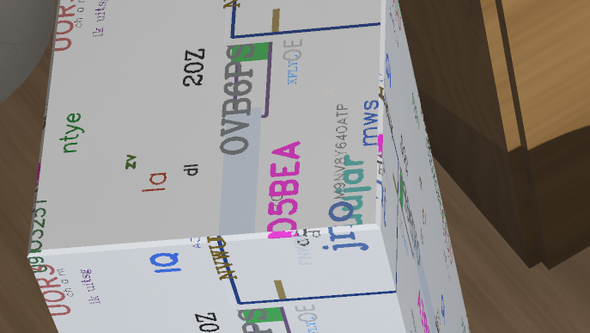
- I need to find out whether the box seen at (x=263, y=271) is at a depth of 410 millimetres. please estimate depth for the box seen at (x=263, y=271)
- I'd say 525 millimetres.
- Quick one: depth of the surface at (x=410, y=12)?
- That's 721 millimetres.
